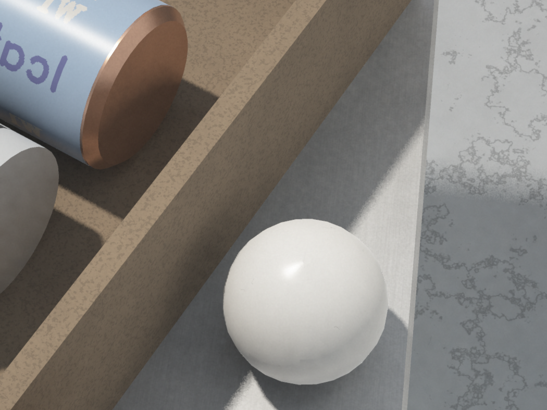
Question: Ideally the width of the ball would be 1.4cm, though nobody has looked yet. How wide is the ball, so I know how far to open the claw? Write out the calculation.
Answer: Distance from the camera ≈ 50.2 cm
Edge pixels: (223, 301), (387, 301)
Apparent span = 387 - 223 = 164 px
Focal length ≈ 1490 px
Actual span = distance from the camera × apparent span / focal length = 50.2 × 164 / 1490 = 5.5 cm
